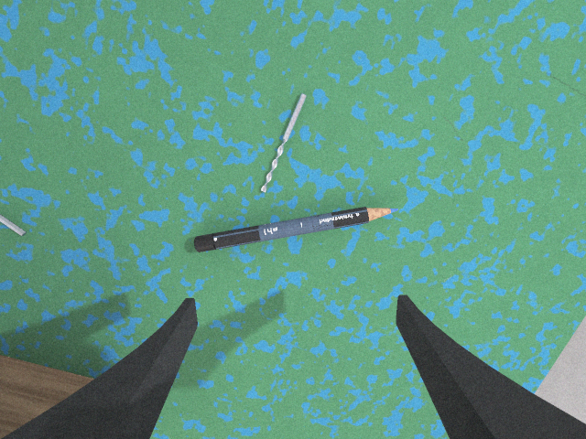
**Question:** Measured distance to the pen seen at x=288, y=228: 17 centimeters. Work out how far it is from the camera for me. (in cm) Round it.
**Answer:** 17

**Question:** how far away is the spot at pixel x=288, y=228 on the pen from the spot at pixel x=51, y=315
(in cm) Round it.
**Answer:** 15

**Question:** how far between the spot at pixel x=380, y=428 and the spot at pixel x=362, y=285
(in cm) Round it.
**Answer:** 11

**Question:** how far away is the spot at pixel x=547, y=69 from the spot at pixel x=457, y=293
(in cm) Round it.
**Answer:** 13

